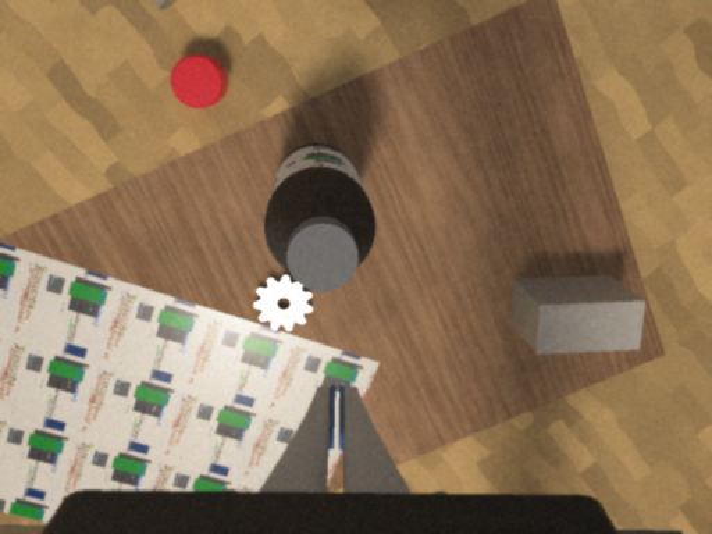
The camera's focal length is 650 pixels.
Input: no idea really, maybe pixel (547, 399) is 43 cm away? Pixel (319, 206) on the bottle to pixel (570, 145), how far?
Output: about 23.2 cm
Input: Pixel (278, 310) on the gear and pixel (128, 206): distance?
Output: about 12.4 cm
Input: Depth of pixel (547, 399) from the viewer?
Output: about 50.7 cm
